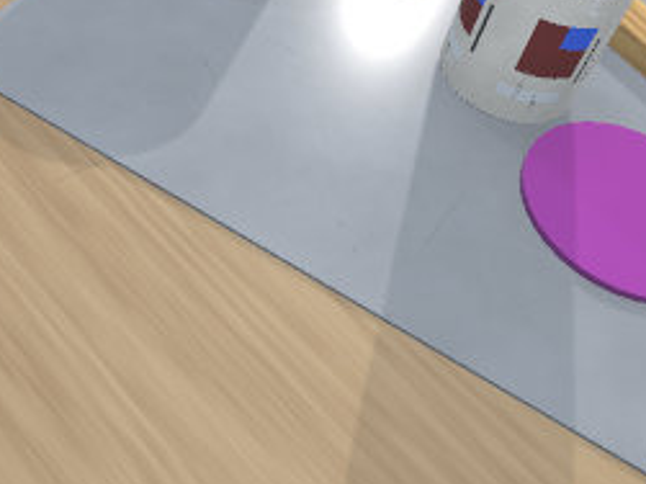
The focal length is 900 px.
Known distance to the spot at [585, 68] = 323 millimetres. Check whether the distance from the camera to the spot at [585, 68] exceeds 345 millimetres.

no

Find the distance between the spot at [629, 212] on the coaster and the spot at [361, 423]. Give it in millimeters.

133 millimetres

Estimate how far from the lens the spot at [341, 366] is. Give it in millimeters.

267 millimetres

